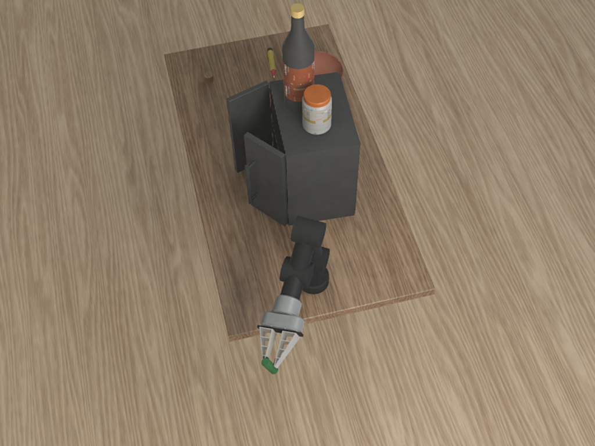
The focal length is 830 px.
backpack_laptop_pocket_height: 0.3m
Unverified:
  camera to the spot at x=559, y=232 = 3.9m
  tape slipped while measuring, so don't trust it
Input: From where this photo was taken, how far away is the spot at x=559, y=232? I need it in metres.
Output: 3.1m
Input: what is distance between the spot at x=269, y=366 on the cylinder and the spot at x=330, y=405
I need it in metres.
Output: 1m
